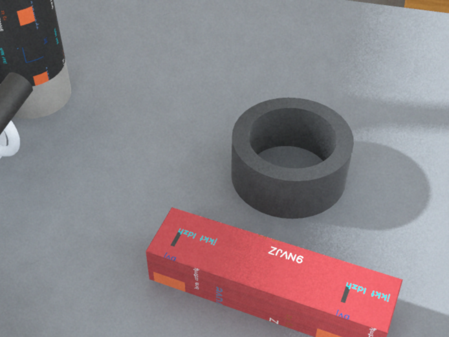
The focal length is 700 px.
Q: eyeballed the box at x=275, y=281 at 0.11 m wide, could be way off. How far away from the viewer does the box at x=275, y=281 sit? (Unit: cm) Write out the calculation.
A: Actual size ≈ 6.0 cm
Endpoints: (258, 317), (283, 242)
Size in pixels = √((283 - 258)² + (317 - 242)²) = 79 px
Depth = focal length · actual size / size in pixels = 700 · 6.0 / 79 = 53.2 cm
